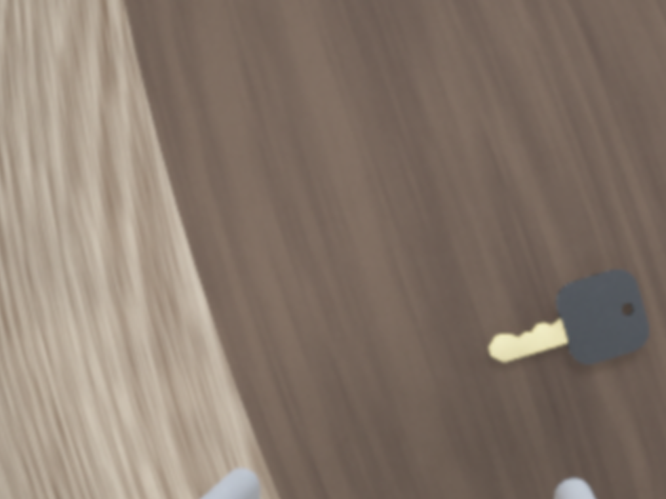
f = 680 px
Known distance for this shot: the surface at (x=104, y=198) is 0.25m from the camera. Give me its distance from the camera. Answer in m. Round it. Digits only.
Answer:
0.25
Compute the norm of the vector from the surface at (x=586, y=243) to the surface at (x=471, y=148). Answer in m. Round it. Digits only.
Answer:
0.05
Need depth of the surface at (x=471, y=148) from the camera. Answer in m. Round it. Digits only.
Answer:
0.22
